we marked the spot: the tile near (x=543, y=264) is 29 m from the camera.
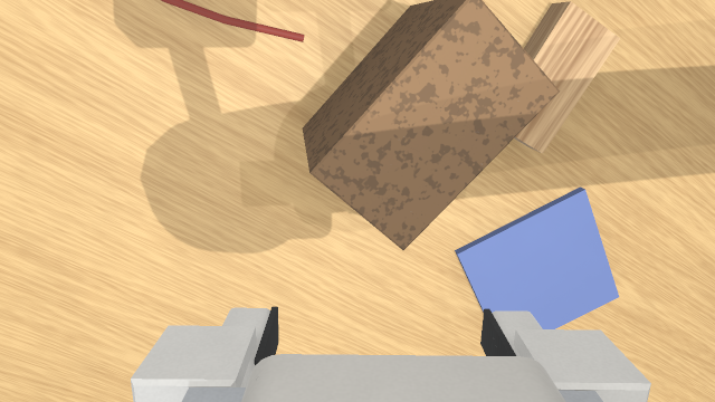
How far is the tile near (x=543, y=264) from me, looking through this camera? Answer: I think there's been a mix-up: it looks like 29 cm, not 29 m.
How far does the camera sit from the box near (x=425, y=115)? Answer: 16.5 cm
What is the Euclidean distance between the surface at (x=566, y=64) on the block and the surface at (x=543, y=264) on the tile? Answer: 12 cm
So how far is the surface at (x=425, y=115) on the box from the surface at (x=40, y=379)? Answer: 27 cm
